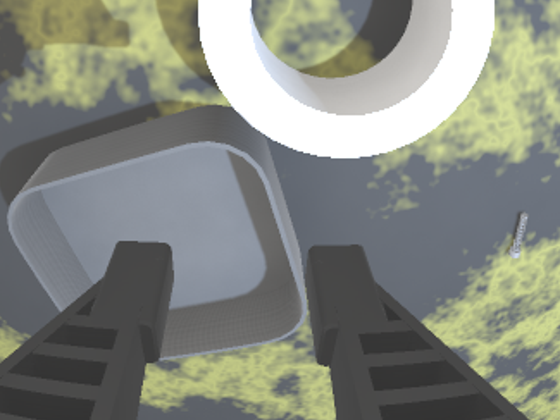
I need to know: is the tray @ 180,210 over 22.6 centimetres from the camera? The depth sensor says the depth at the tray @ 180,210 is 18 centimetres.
no
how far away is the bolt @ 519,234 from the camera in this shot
about 19.5 centimetres
